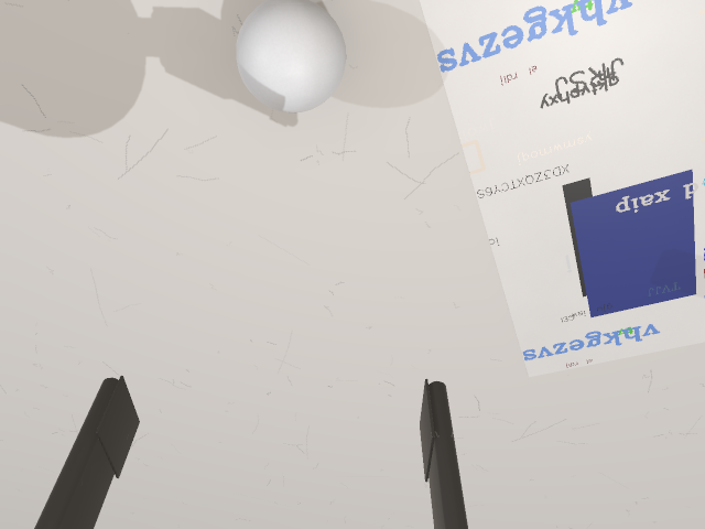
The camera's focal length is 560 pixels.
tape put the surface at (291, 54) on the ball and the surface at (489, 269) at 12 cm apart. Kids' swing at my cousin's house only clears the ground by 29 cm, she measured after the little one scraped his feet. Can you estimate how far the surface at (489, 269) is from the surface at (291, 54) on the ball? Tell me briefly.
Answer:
I get 12 cm.
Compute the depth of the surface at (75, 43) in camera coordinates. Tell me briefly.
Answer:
The camera is 18 cm from the surface at (75, 43).
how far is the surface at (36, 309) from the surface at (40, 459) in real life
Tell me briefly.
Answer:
12.6 cm
